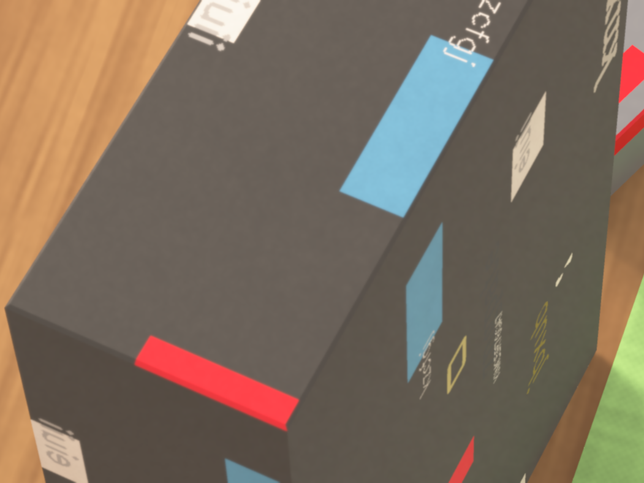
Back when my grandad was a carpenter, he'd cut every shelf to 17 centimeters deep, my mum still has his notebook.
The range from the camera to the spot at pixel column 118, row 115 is 90 centimeters.
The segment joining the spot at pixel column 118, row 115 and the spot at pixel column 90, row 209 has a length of 29 centimeters.
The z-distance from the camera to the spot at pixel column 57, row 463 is 65 centimeters.
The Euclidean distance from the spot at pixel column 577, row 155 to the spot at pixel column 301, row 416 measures 16 centimeters.
